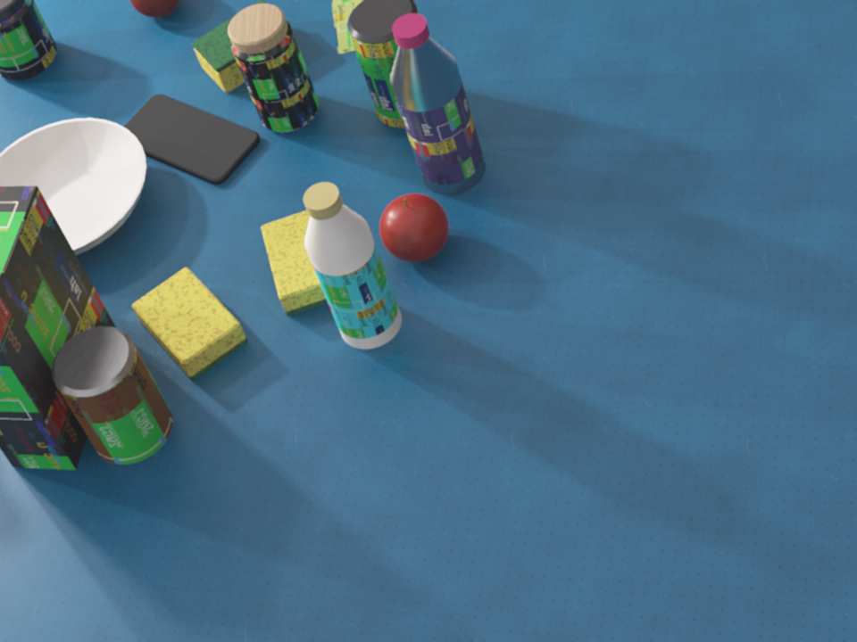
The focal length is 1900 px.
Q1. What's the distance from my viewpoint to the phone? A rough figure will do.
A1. 6 ft, roughly.

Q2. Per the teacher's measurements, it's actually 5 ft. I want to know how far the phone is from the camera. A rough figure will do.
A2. It's 5 ft, as stated.

